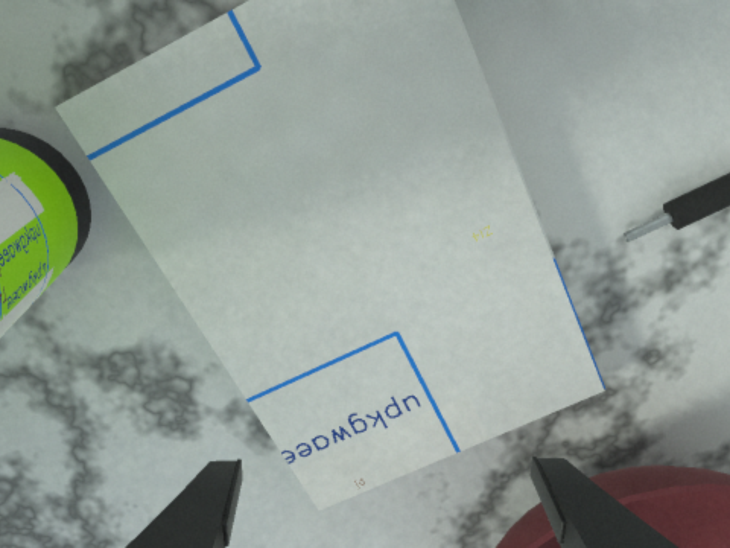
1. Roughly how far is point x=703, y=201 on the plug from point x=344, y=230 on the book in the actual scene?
~0.128 m.
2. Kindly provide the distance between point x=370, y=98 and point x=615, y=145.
~0.093 m.
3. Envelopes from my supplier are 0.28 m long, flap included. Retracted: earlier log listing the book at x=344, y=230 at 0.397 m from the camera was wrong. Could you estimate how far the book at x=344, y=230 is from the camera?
~0.222 m.
